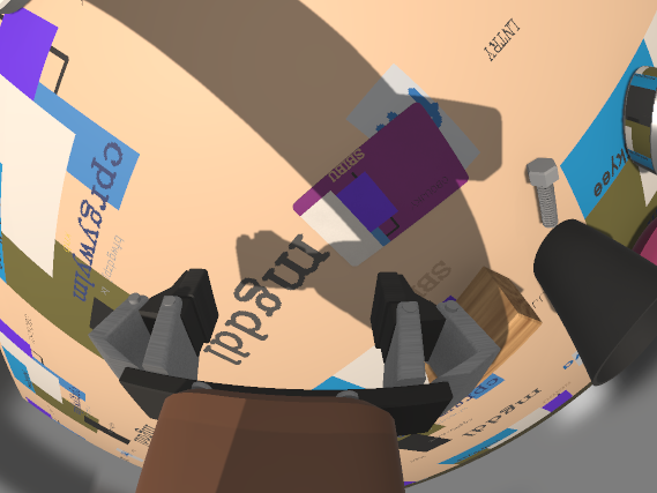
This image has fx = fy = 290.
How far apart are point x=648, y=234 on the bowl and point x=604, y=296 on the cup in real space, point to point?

0.155 m

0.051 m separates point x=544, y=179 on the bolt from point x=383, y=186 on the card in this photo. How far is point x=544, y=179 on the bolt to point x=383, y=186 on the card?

0.051 m

